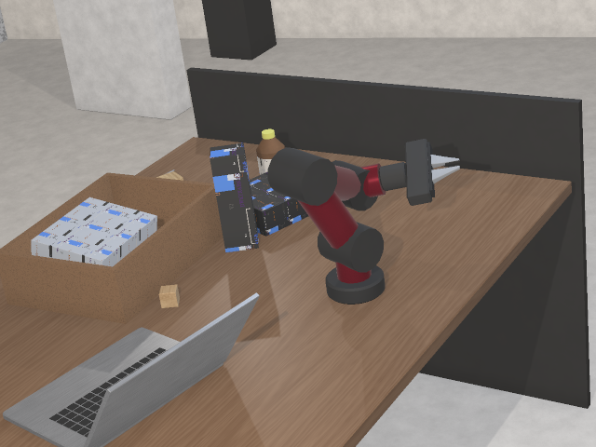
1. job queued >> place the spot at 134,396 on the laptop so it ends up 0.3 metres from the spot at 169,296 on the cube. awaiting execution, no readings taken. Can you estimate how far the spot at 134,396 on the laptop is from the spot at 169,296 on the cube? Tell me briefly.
Around 0.5 metres, point to point.
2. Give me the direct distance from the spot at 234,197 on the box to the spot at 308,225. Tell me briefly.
Estimated: 0.2 metres.
